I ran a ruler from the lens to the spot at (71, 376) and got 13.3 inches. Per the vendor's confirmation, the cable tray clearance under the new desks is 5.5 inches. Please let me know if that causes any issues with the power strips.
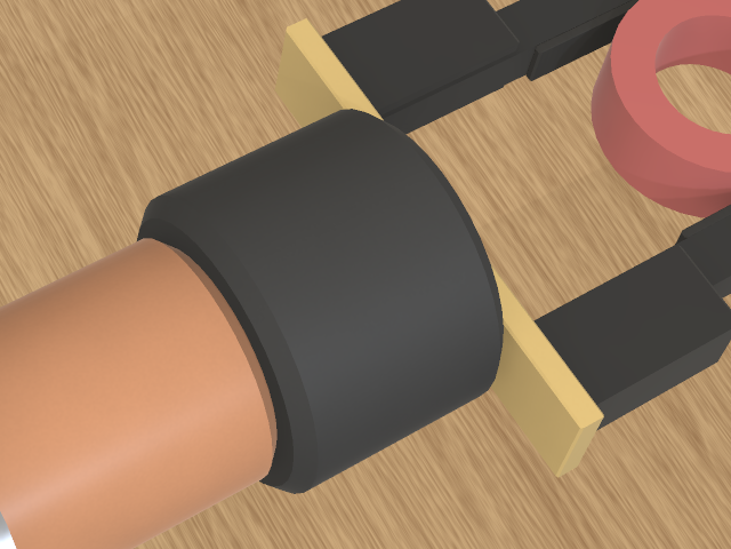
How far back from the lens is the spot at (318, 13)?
56.6 inches

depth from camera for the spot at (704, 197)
15.7 inches

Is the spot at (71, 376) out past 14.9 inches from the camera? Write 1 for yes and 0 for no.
0

